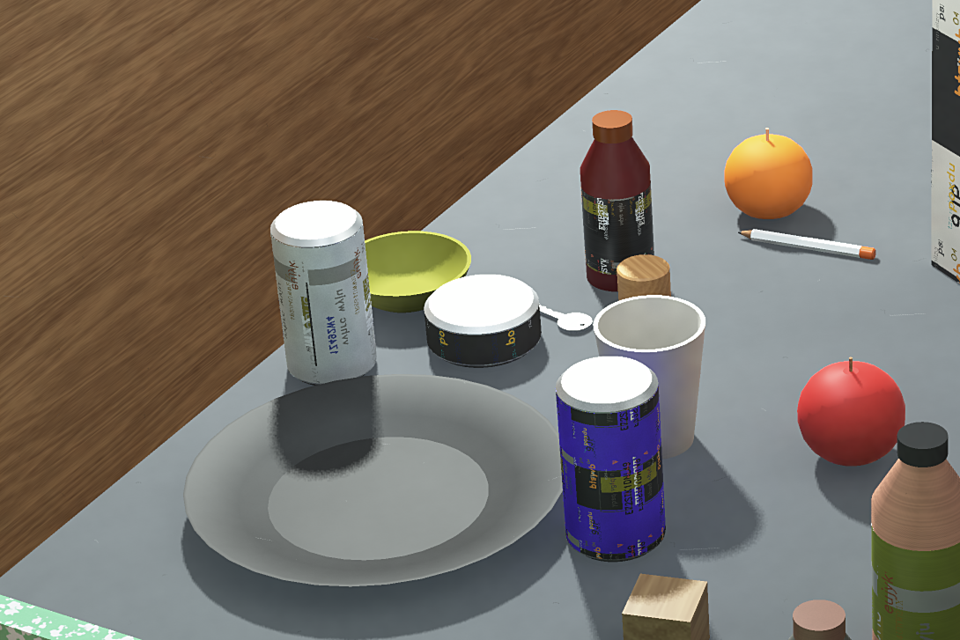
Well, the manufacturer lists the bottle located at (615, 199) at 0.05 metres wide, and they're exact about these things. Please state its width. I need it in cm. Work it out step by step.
Actual size ≈ 5.0 cm, as given
There's nothing to calculate: the width is 5.0 cm.
